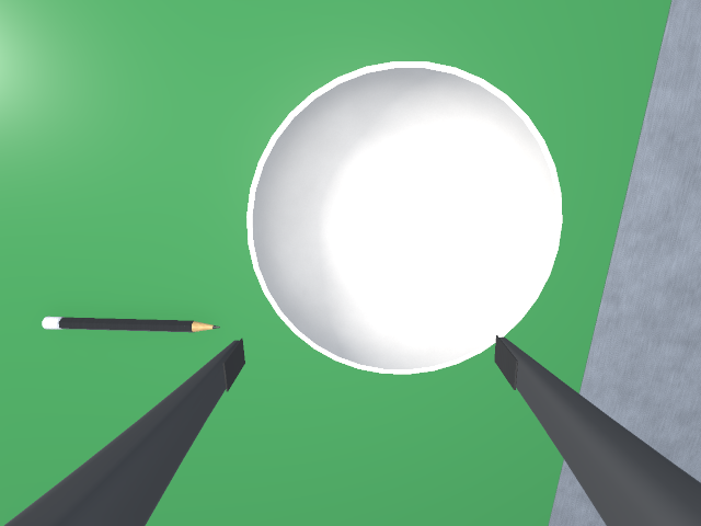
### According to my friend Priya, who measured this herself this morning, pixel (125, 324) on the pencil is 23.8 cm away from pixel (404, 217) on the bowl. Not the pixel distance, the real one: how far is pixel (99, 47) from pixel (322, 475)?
Roughly 38.5 cm

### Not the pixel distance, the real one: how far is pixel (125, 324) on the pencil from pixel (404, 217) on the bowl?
23.8 cm

